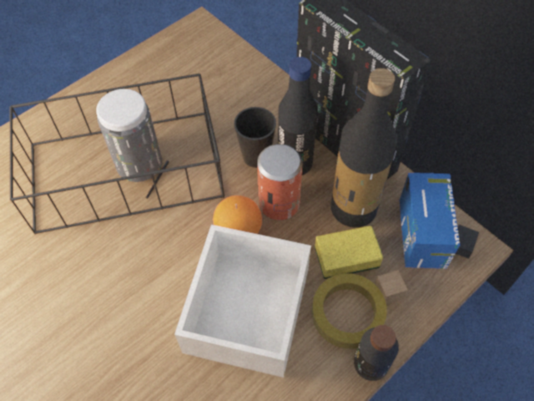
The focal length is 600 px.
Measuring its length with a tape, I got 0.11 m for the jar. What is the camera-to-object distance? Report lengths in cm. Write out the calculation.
Real size = 11.0 cm (your figure)
Endpoints: (117, 90), (139, 173)
Apparent size = √((139 - 117)² + (173 - 90)²) = 86 px
Depth = focal length · real size / apparent size = 600 · 11.0 / 86 = 76.7 cm
